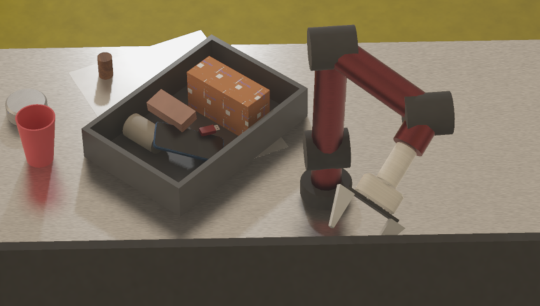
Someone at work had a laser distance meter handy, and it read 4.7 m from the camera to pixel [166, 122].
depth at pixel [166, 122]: 4.7 m
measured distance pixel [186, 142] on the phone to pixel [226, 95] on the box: 0.15 m
